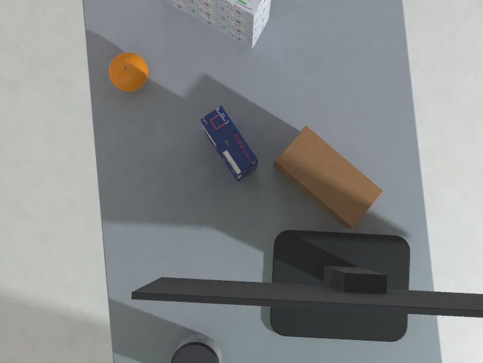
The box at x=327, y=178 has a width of 0.08 metres.
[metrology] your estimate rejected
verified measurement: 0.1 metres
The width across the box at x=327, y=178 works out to 0.1 metres.
